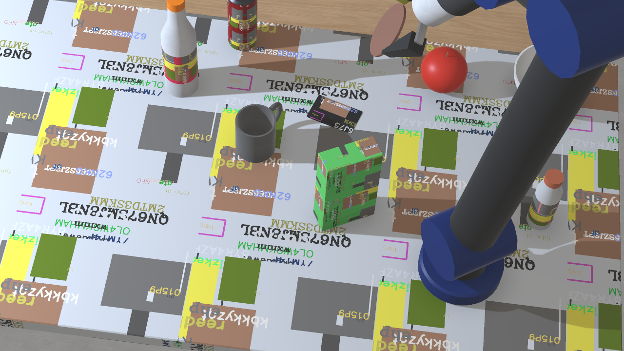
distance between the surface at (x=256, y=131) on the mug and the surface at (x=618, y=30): 3.1ft
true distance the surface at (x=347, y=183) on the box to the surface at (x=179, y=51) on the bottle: 1.2ft
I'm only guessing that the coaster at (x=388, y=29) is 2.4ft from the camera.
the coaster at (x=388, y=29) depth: 6.5ft
